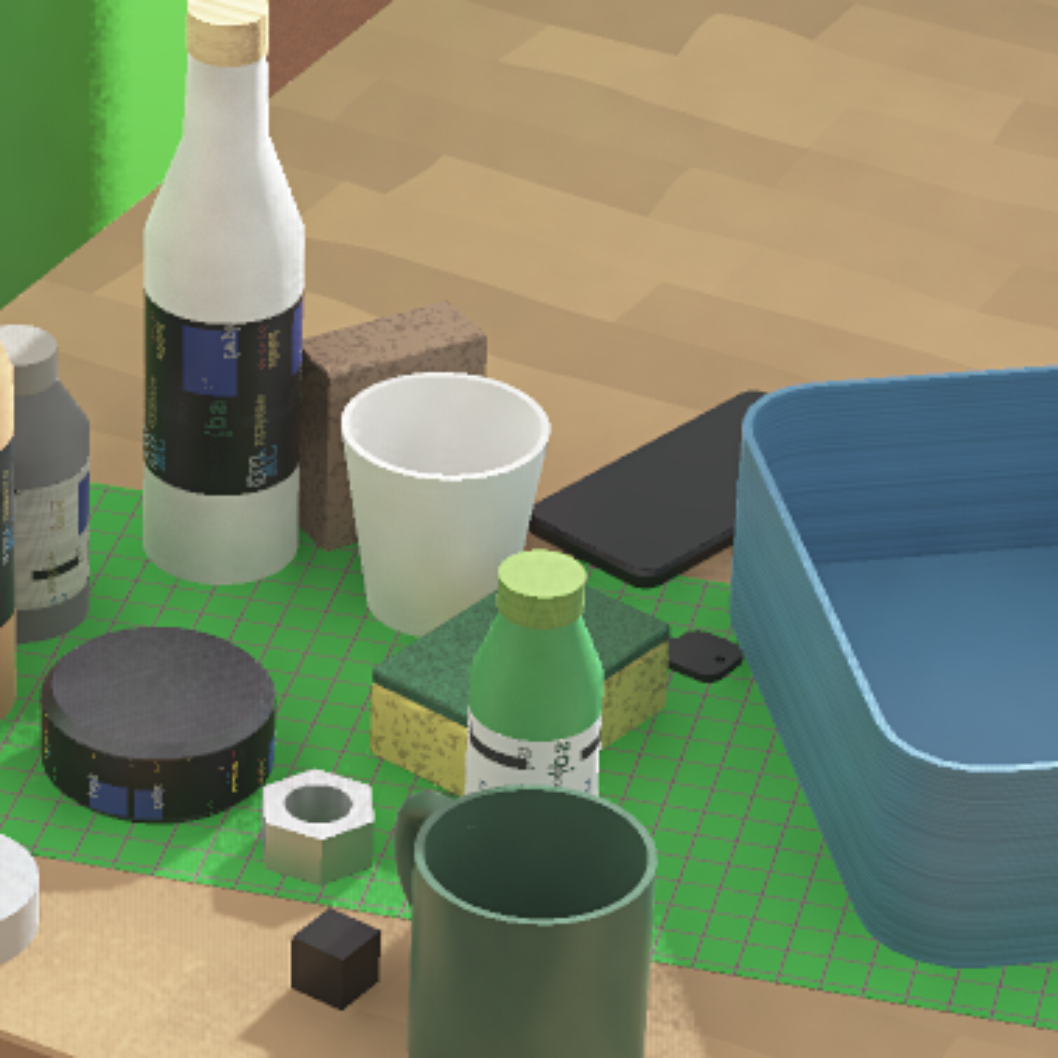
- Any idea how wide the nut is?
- Just about 0.04 m.
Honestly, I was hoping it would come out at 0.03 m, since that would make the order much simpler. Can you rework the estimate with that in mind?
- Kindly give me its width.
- About 0.04 m.
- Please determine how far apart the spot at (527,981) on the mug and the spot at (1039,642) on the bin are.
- The distance is about 0.36 m.
